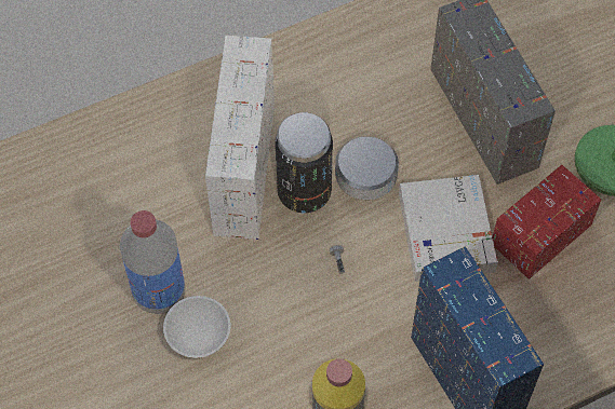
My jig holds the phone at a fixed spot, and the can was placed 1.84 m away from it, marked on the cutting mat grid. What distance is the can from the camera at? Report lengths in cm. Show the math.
Depth ~ 184.0 cm (as stated)
There's nothing to calculate: the depth is 184.0 cm.
